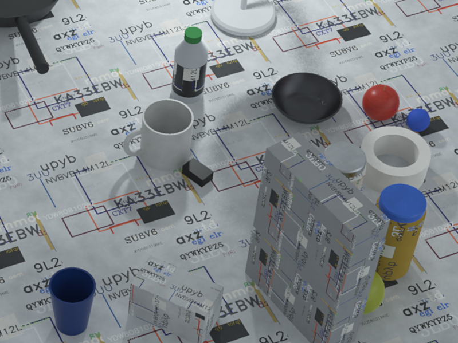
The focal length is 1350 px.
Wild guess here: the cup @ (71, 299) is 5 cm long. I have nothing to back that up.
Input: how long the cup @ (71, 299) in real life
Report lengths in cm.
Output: ~10 centimeters
